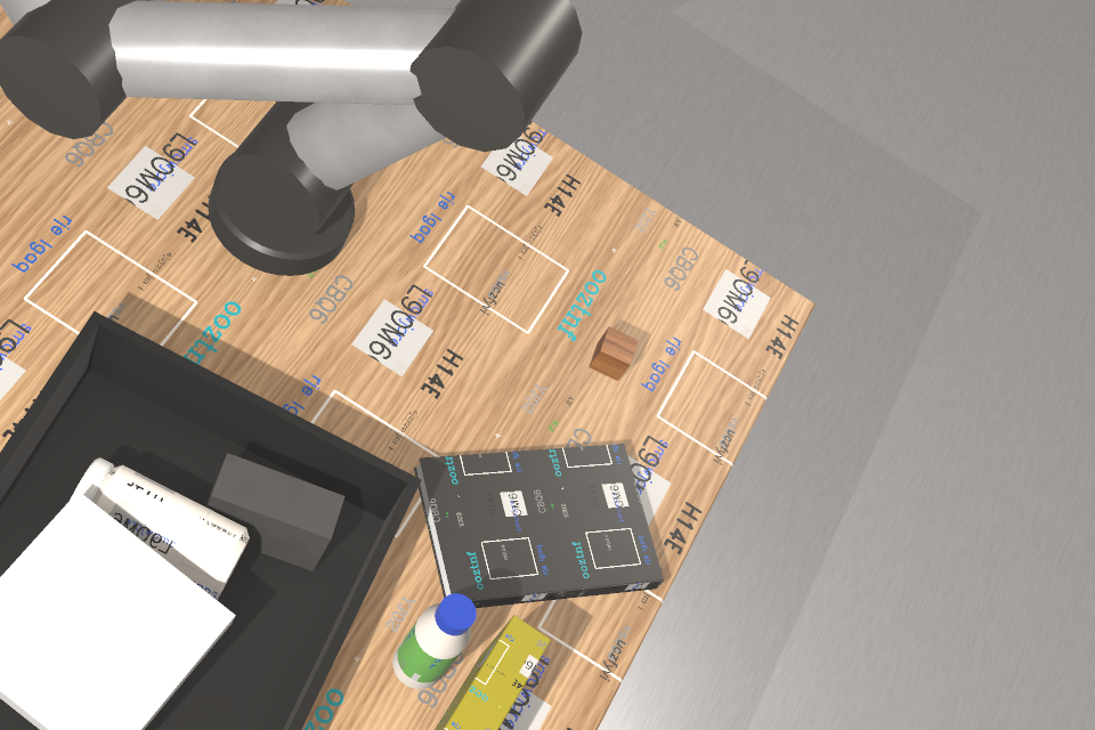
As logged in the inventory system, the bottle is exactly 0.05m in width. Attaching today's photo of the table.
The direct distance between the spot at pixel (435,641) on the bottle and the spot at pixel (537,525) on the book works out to 0.23m.
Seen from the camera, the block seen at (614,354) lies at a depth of 2.03m.
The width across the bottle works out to 0.05m.
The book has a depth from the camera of 1.9m.
